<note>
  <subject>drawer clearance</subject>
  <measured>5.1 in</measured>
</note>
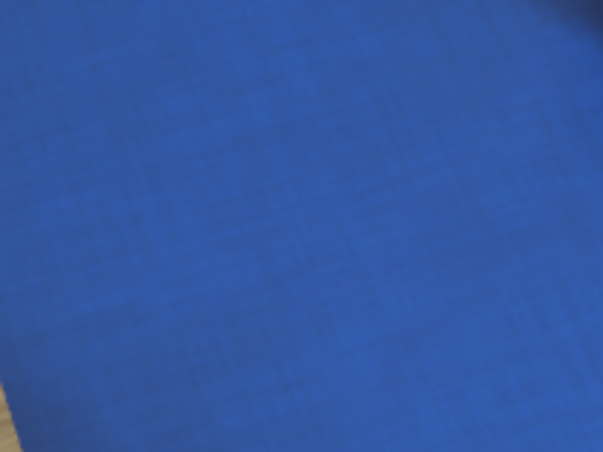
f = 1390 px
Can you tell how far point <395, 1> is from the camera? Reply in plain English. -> Maybe 9.9 in.
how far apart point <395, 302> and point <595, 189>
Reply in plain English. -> About 1.6 in.
